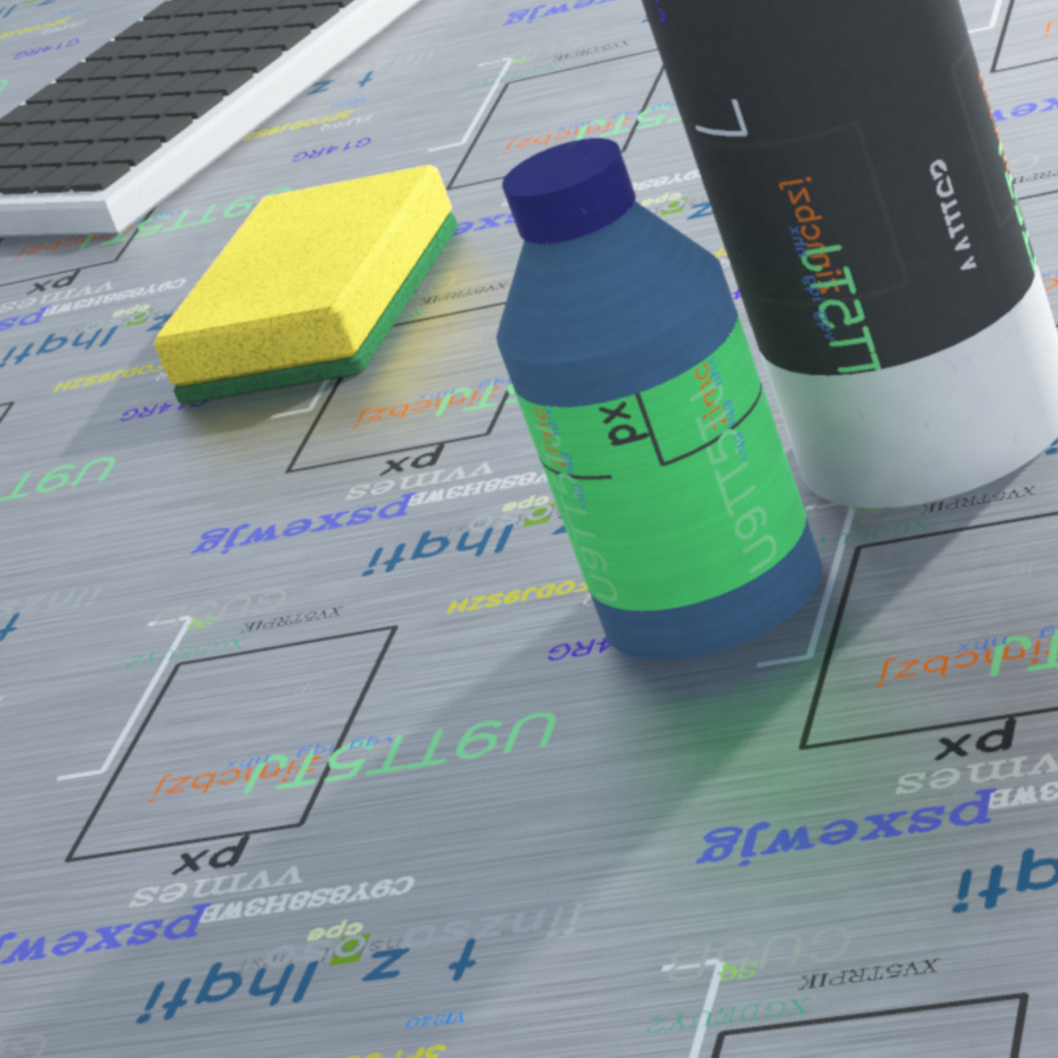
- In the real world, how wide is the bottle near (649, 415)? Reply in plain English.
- Roughly 5.8 centimetres.
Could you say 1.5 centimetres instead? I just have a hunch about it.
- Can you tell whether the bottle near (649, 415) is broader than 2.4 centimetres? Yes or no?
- yes
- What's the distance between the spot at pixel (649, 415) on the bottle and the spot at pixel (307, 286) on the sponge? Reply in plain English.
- It's about 28.8 centimetres.
